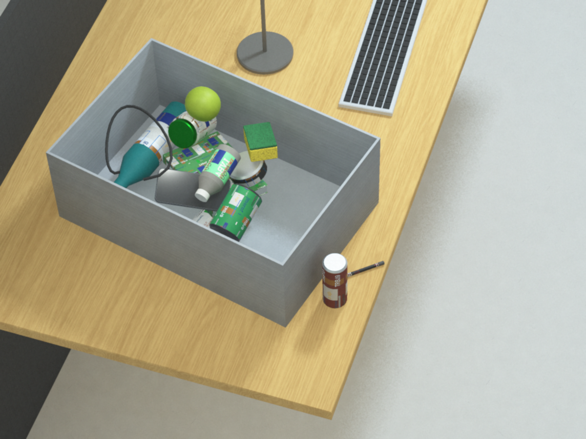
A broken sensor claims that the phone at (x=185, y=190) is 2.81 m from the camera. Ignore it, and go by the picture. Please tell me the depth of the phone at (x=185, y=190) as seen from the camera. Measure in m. 3.6
